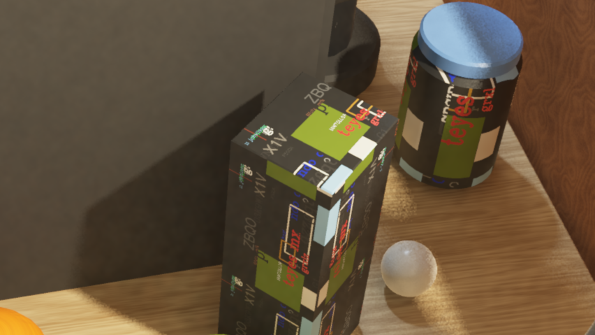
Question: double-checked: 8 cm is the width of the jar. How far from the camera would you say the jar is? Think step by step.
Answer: Physical size ≈ 8.0 cm, as given
Edges: (404, 82), (510, 108)
Size in pixels = √((510 - 404)² + (108 - 82)²) = 109 px
Focal length ≈ 1130 px
Distance = focal length × physical size / size in pixels = 1130 × 8.0 / 109 = 82.9 cm
